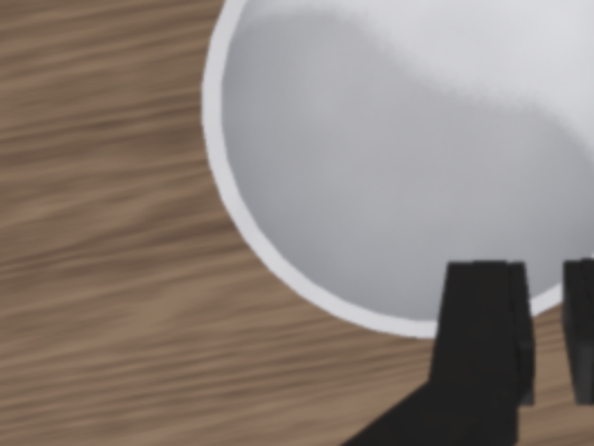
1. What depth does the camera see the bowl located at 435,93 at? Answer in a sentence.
The depth is 17.9 centimeters.
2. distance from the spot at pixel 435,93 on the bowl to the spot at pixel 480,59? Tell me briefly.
Looks like 1.1 centimeters.
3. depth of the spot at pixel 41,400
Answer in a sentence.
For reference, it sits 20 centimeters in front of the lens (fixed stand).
It's 20 centimeters away.
